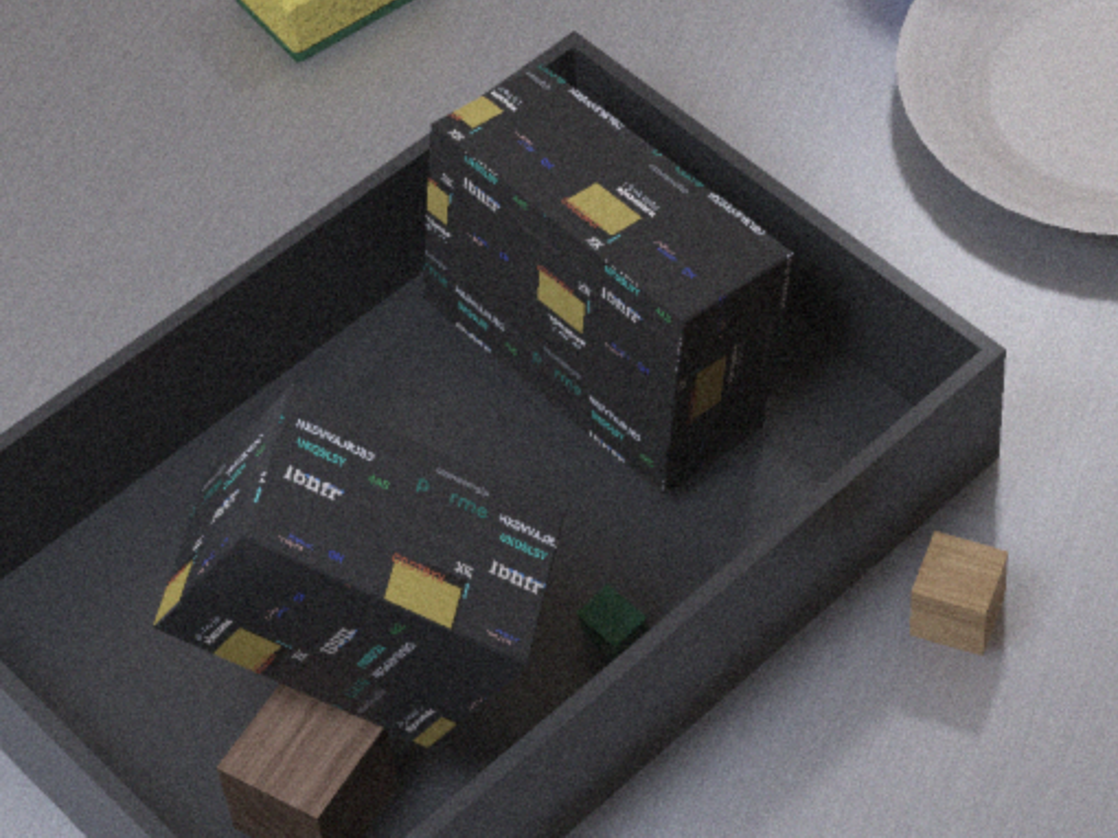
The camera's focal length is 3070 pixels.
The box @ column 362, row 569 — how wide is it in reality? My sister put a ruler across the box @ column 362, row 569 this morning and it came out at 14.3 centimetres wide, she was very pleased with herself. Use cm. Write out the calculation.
True size = 14.3 cm (given)
So the width is 14.3 cm.
